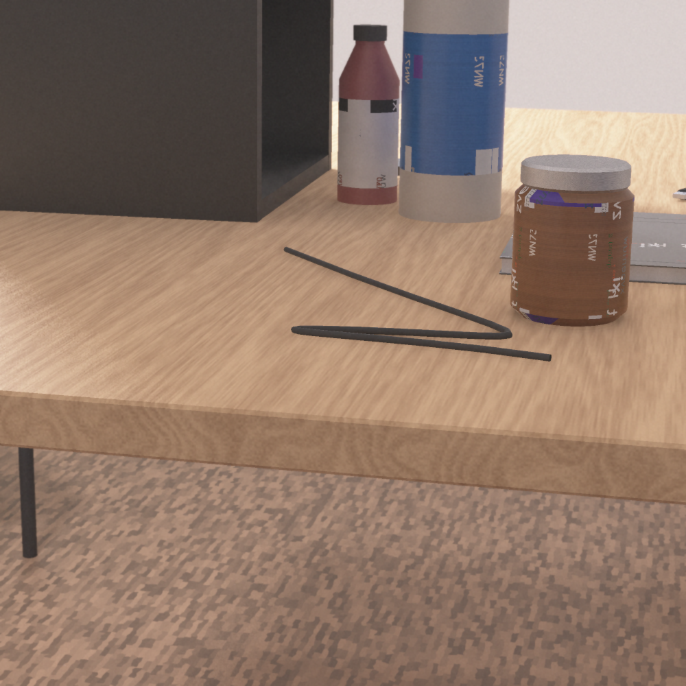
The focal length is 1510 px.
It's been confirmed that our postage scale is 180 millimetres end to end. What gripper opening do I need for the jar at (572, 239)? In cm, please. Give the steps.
Distance ≈ 92.7 cm
Opposite edges: (513, 237), (631, 243)
Span in the image = sqrt((631 - 513)^2 + (243 - 237)^2) = 118 px
Physical span = distance * span in the image / focal length = 92.7 * 118 / 1510 = 7.2 cm
